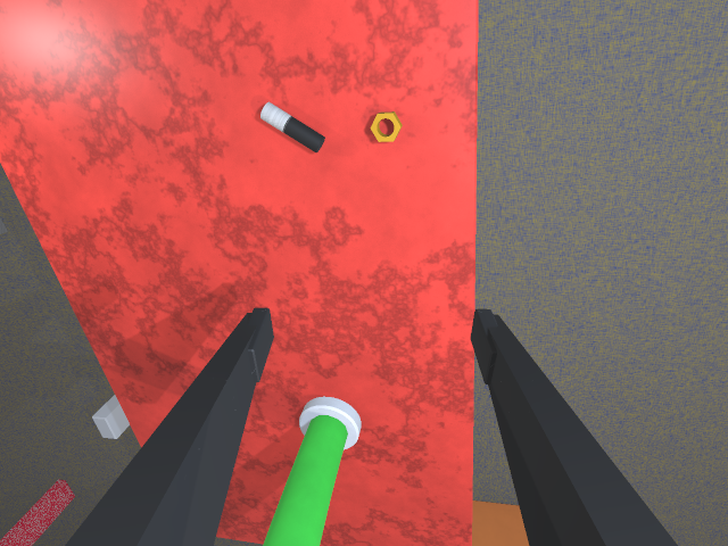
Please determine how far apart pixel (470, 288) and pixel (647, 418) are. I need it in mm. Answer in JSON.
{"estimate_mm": 1398}
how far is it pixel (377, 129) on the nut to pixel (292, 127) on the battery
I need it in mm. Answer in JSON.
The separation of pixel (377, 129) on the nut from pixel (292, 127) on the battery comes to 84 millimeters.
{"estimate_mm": 84}
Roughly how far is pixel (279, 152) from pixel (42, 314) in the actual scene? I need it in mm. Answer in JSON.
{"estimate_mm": 1965}
